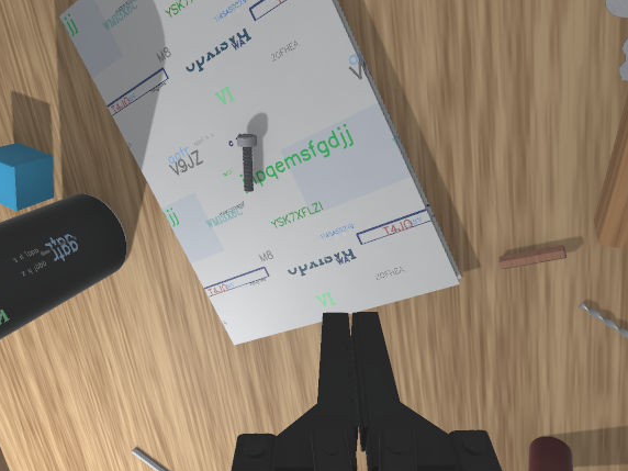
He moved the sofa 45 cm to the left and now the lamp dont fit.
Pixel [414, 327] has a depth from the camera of 32.6 cm.
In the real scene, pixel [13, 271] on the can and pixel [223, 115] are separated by 15.3 cm, point to point.
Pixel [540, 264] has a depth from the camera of 28.3 cm.
